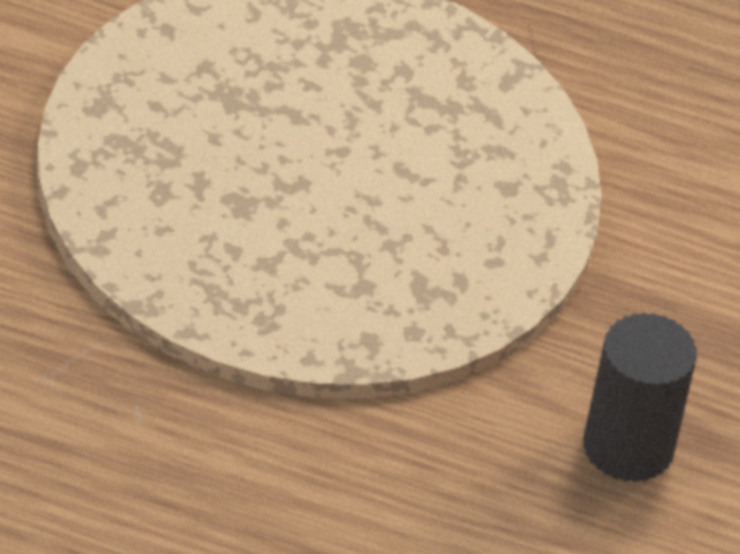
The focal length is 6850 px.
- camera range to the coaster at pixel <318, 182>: 4.2 ft
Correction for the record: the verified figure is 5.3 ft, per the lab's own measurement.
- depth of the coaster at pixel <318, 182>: 5.3 ft
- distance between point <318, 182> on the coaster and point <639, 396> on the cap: 0.4 ft
